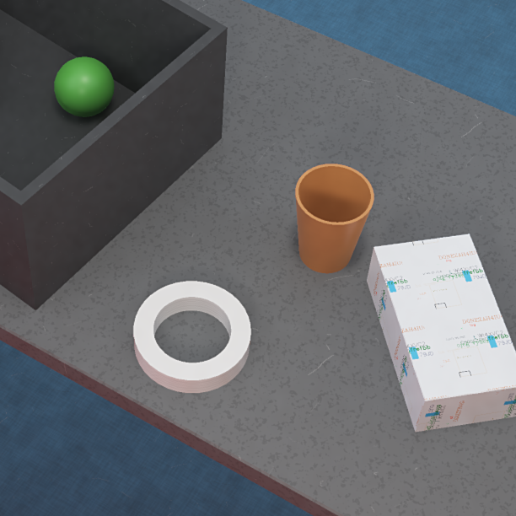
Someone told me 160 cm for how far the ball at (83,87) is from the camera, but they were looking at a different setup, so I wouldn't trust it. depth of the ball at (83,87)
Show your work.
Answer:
True size ≈ 6.5 cm
Endpoints: (54, 86), (113, 86)
Size in the image = 113 − 54 = 59 px
Focal length ≈ 1290 px
Depth = focal length × true size / size in the image = 1290 × 6.5 / 59 = 142.1 cm
